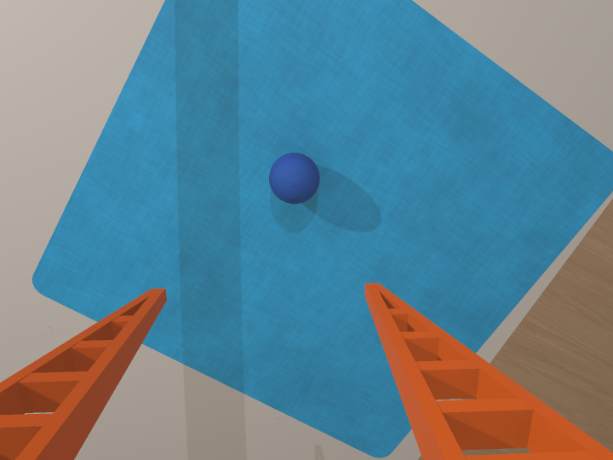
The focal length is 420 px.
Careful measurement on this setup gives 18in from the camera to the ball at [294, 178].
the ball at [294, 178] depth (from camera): 18in.
